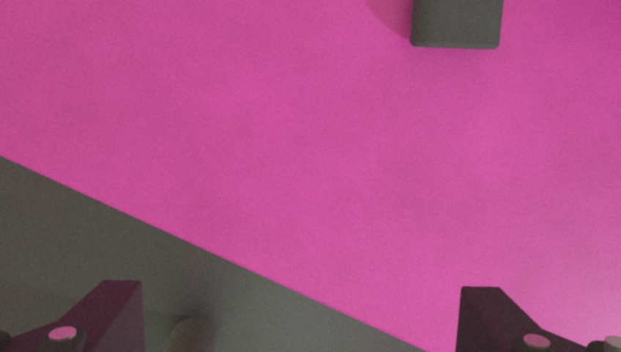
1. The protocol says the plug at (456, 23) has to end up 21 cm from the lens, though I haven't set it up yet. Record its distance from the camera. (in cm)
approximately 23.3 centimeters
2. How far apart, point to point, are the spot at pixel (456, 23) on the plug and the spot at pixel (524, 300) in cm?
approximately 14.8 centimeters
